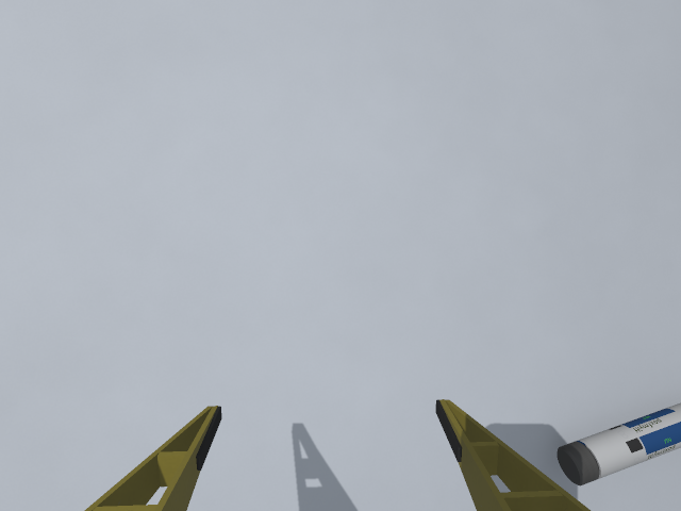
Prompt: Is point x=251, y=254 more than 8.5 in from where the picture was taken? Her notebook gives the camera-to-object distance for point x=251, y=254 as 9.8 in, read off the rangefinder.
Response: yes

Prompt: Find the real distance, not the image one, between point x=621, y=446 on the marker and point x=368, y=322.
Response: approximately 6.6 in

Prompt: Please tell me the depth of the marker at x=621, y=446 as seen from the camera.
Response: approximately 9.8 in

